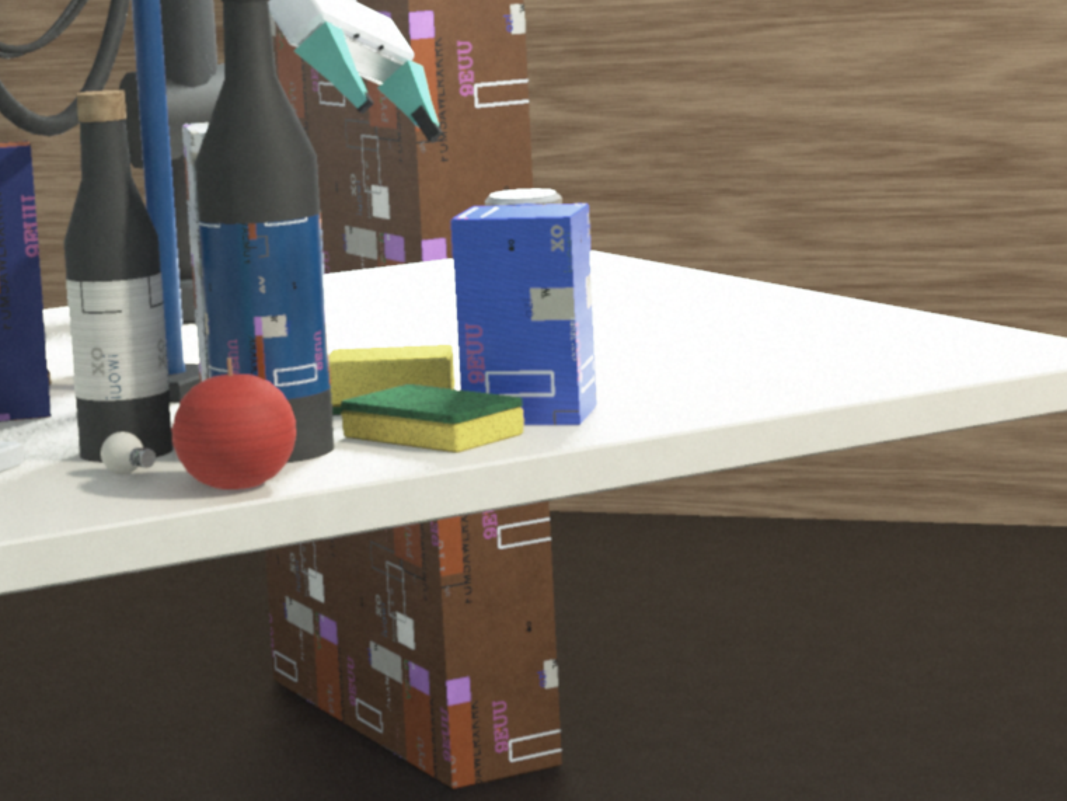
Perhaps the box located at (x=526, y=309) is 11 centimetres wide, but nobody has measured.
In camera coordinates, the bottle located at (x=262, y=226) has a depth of 157 centimetres.
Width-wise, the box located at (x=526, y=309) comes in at 9 centimetres.
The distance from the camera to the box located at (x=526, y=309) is 165 centimetres.
